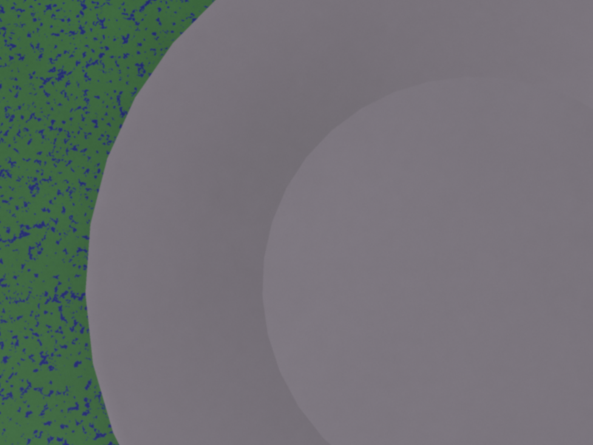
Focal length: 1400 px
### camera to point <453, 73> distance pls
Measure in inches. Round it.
Roughly 13 inches

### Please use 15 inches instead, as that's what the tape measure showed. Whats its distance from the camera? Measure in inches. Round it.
15 inches

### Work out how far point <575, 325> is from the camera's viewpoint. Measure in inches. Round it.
Roughly 14 inches

